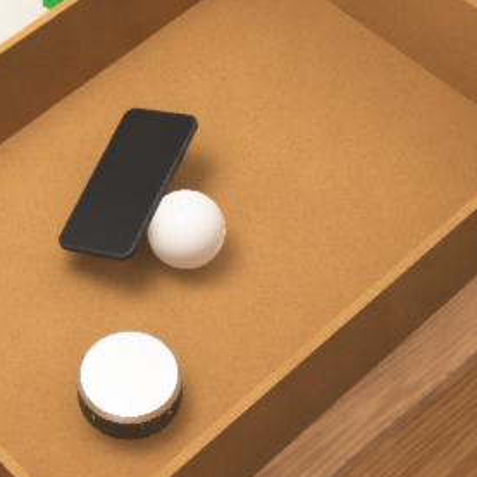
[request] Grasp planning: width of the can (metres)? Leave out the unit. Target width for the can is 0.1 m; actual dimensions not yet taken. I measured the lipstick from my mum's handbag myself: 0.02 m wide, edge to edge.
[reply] 0.08
